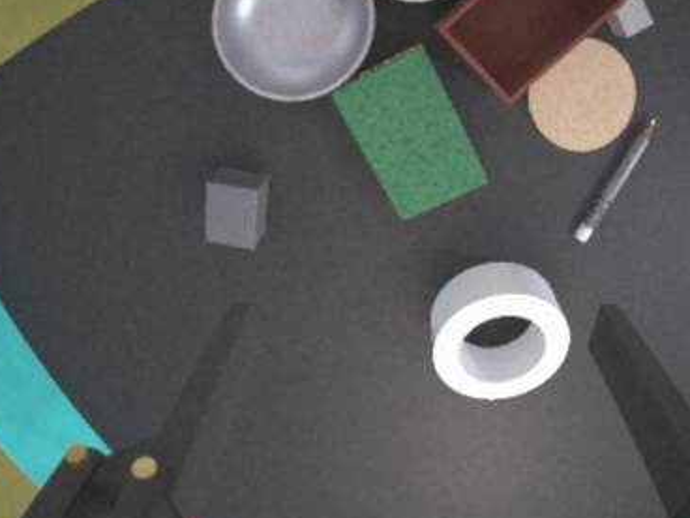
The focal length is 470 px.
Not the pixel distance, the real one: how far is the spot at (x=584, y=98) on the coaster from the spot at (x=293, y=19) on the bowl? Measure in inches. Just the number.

8.6

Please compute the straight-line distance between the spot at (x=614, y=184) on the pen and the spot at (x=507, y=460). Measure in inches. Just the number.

14.4

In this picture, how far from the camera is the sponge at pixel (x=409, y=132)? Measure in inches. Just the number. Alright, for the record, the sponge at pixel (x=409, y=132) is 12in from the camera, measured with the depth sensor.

12

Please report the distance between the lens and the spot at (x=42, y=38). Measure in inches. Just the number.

12.4

